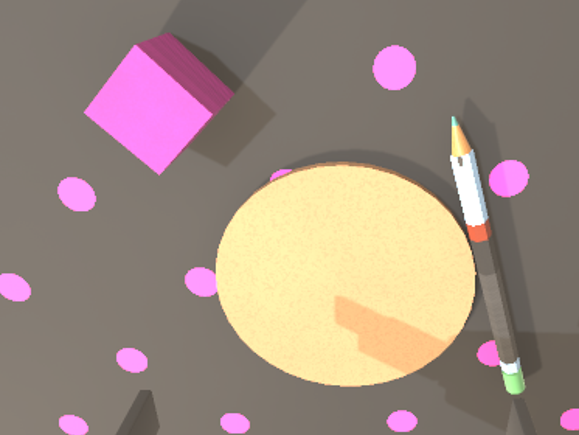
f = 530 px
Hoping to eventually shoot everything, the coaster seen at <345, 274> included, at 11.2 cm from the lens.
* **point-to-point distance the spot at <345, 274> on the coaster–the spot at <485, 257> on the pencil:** 5.4 cm.
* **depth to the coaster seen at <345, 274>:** 20.7 cm.
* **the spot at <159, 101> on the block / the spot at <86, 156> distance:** 5.7 cm.
